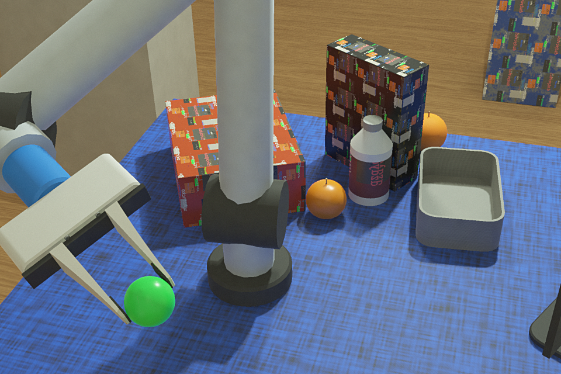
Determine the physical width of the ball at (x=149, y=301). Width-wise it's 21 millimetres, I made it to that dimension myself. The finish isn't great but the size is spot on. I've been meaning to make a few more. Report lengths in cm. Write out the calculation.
Real size ≈ 2.1 cm, as given
Answer: 2.1 cm
